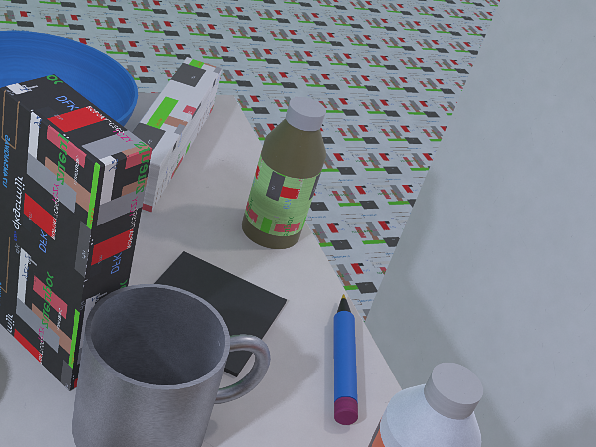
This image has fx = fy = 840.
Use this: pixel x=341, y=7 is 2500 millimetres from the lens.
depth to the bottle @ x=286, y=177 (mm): 513
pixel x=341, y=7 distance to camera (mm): 2500
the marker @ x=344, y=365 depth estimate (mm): 463
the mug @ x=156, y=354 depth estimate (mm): 424
